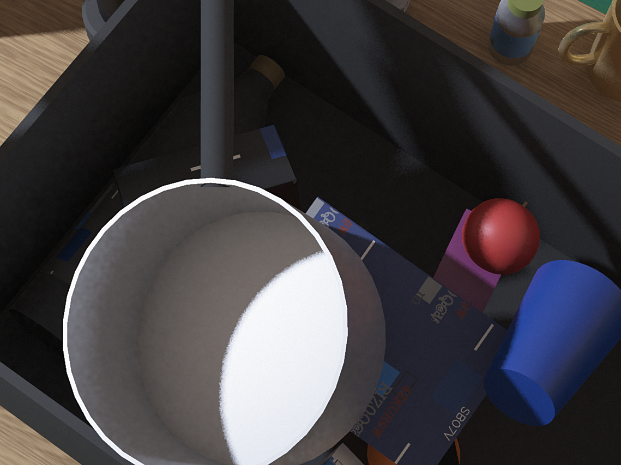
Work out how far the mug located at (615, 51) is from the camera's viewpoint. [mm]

1229 mm

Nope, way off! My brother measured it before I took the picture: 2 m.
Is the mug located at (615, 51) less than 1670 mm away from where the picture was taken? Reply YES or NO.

NO

